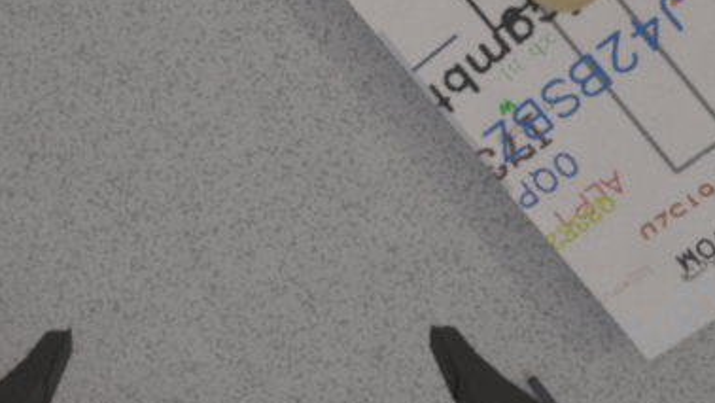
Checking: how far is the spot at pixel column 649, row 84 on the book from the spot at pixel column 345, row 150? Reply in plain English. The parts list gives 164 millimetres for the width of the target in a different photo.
Going straight from the spot at pixel column 649, row 84 on the book to the spot at pixel column 345, row 150 covers 96 millimetres.

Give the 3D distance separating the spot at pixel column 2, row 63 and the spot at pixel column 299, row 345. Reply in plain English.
Going straight from the spot at pixel column 2, row 63 to the spot at pixel column 299, row 345 covers 147 millimetres.

